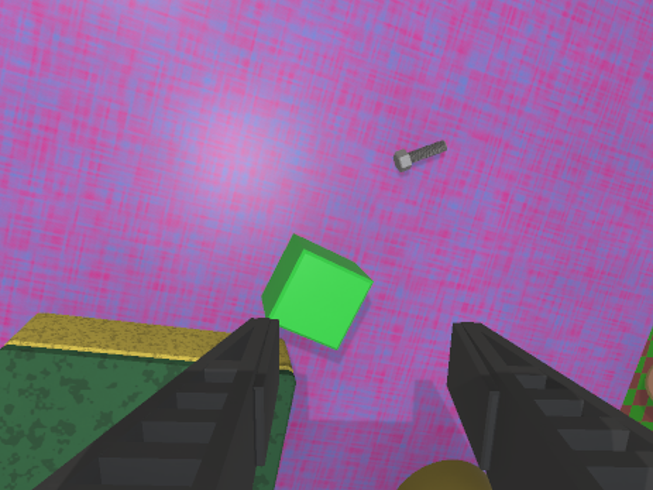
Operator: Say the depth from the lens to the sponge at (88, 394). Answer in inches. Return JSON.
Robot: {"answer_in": 6.4}
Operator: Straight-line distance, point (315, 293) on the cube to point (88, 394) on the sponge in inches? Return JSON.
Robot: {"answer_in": 3.3}
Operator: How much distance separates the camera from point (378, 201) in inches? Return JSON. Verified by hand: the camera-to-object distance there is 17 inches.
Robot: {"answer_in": 17}
